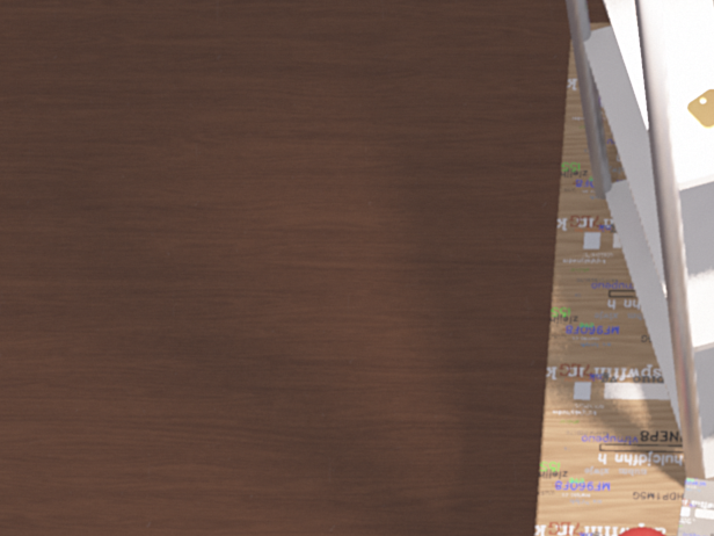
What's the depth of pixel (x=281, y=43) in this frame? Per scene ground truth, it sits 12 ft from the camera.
12 ft
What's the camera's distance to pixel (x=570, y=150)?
8 ft
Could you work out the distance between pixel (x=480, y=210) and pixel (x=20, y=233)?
2.1 ft
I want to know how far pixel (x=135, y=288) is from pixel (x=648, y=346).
4.3 ft
